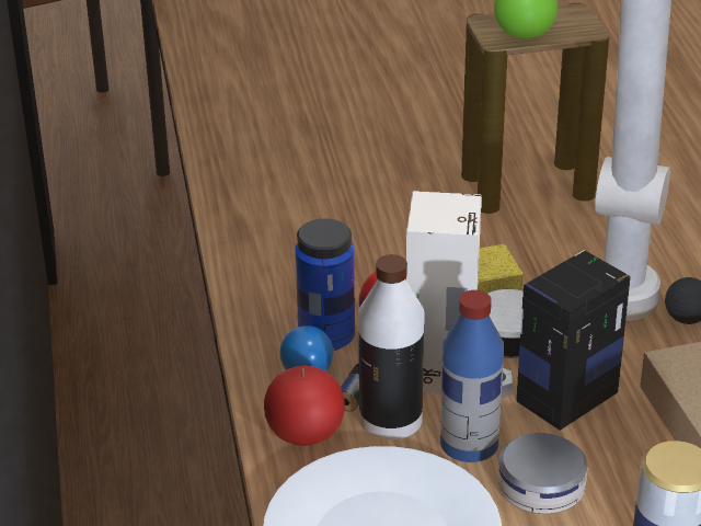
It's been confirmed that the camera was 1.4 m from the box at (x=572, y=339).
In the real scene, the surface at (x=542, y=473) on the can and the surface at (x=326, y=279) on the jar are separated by 0.3 m, point to point.
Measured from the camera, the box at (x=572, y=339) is 1.4 m away.
